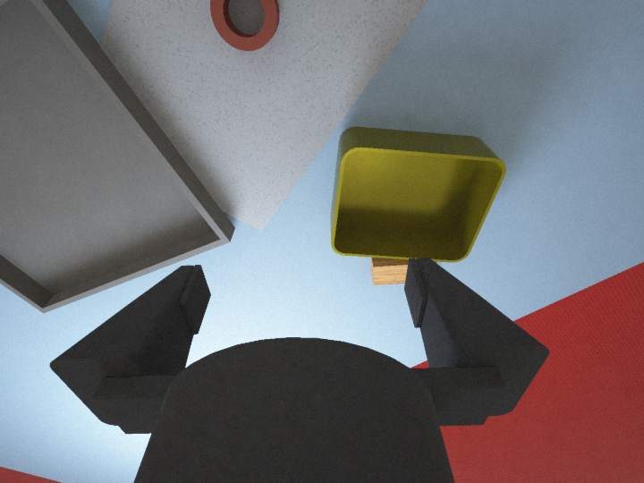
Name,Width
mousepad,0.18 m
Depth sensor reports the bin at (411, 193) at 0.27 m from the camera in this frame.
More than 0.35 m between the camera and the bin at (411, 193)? no
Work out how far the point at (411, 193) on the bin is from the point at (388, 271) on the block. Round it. about 0.07 m
